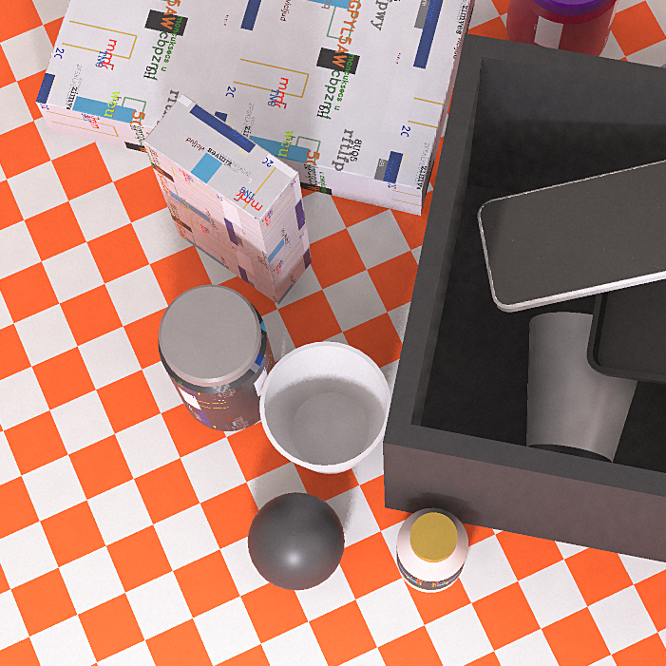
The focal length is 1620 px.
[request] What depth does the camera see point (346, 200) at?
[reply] 1.192 metres
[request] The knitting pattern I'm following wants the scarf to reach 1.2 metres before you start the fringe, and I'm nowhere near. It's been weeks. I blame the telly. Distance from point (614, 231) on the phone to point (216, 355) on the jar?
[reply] 0.26 metres
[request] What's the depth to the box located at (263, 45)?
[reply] 1.169 metres
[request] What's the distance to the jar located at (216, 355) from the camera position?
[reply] 1.019 metres
